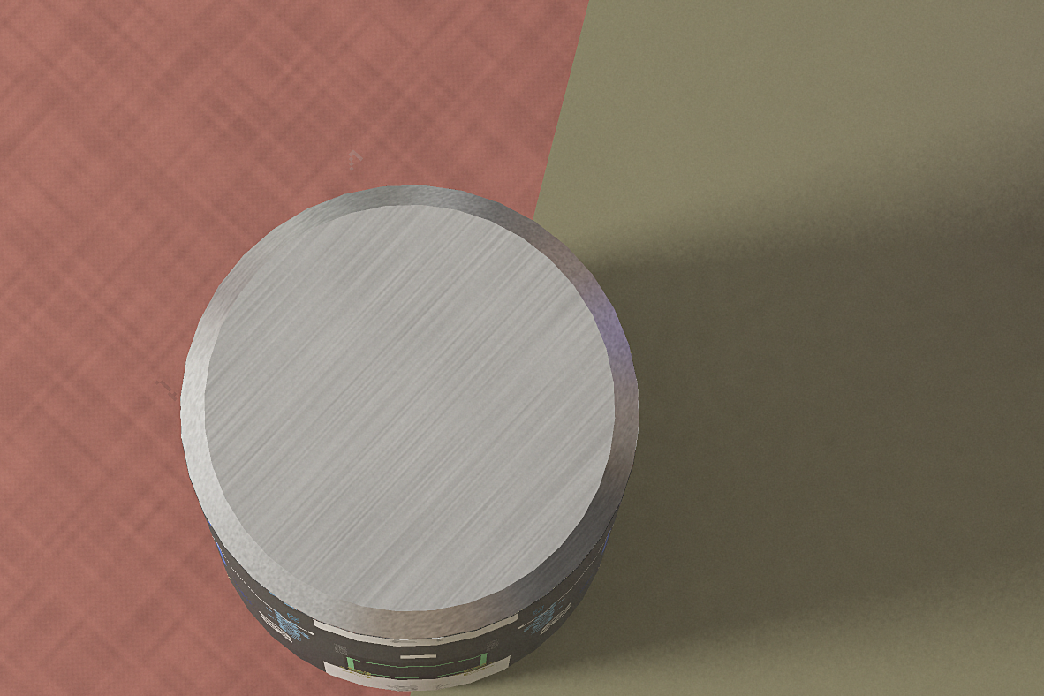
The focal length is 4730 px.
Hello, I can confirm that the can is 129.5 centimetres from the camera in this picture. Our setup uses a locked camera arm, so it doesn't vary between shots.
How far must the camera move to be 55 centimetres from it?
74.5 centimetres
